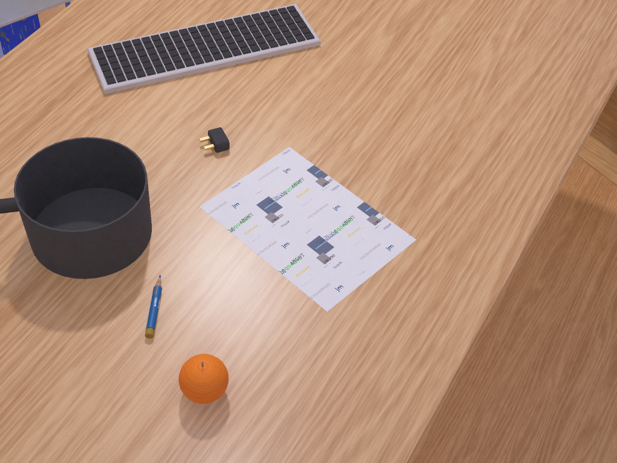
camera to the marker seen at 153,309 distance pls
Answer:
1.39 m
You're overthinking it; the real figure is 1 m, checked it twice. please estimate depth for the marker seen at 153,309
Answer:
1 m
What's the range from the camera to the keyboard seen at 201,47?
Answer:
1.29 m
